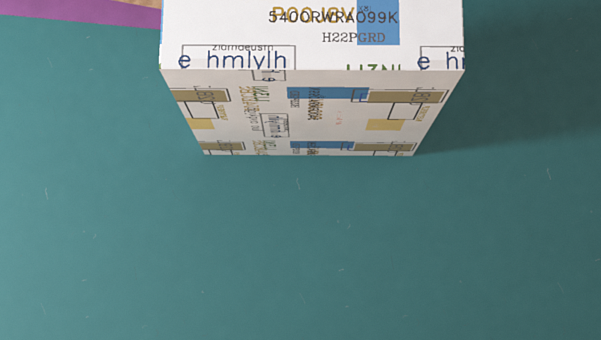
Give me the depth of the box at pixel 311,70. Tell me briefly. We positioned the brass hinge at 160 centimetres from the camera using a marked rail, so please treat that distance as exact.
Close to 44.8 centimetres.
